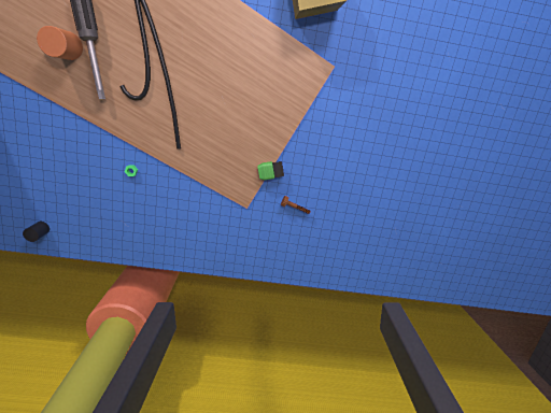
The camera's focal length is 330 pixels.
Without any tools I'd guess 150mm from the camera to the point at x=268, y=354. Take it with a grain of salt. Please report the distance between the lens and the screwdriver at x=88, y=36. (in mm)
348
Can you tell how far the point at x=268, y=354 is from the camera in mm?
699
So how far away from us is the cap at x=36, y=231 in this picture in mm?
414
